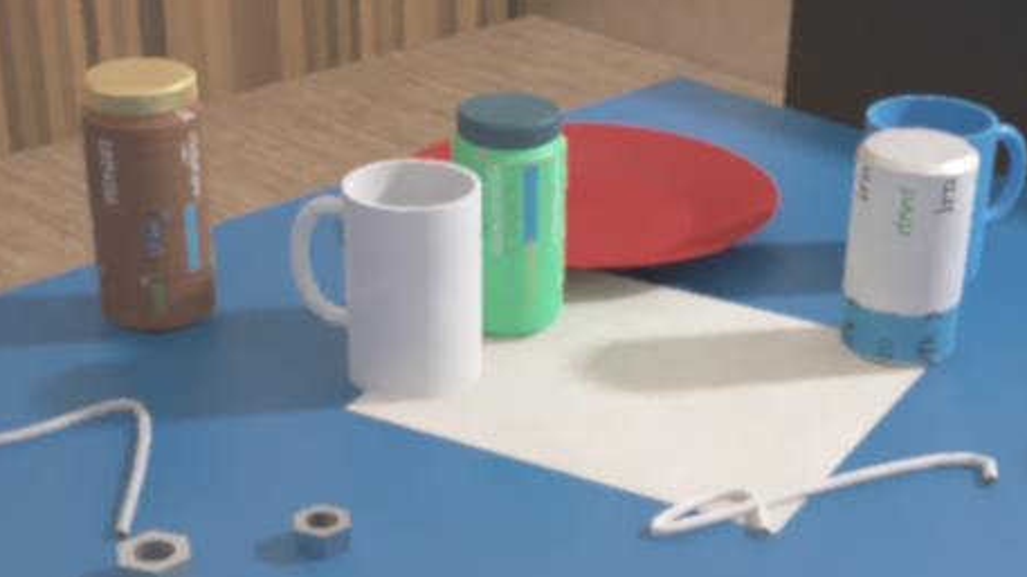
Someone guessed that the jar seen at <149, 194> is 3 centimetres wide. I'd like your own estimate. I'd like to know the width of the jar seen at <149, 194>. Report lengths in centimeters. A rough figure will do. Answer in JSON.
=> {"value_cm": 7}
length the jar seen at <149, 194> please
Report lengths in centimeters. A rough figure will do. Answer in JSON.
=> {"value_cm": 15}
